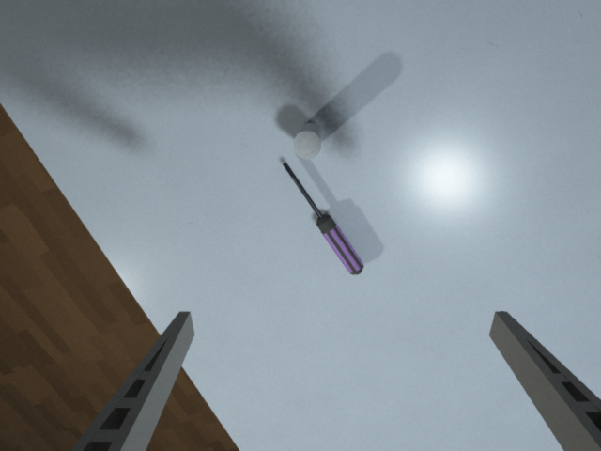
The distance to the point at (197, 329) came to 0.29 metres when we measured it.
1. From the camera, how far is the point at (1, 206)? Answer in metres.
The camera is 1.017 metres from the point at (1, 206).
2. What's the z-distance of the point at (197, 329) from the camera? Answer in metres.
That's given as 0.29 metres.
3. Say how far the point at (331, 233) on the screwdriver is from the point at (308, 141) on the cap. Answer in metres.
I get 0.067 metres.
